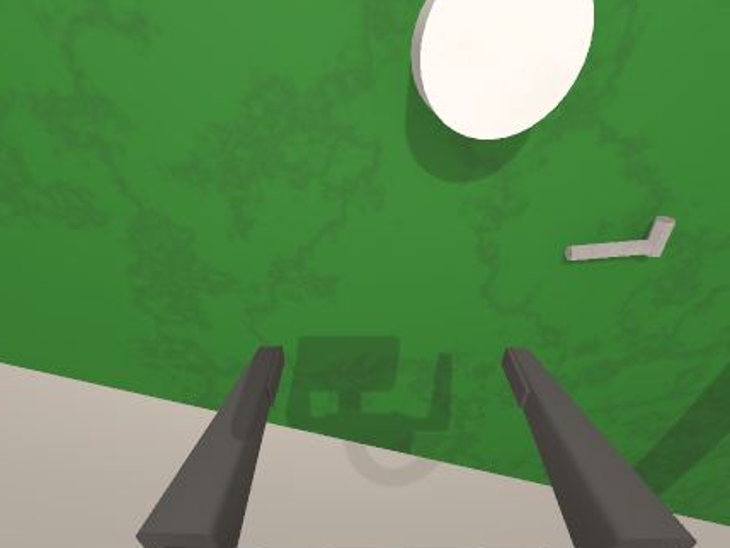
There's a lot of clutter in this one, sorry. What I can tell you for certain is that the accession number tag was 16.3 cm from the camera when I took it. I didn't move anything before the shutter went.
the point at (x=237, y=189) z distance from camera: 16.1 cm
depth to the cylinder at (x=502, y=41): 11.1 cm
